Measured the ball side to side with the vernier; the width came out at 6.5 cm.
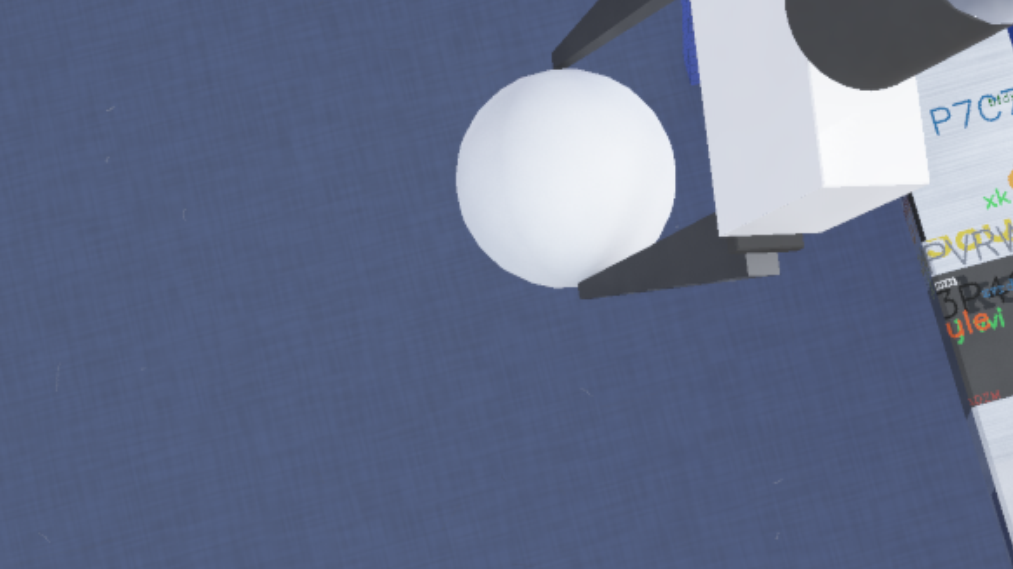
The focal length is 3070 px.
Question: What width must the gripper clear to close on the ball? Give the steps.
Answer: Actual span = 6.5 cm (your figure)
No estimate is needed, so the answer is 6.5 cm.
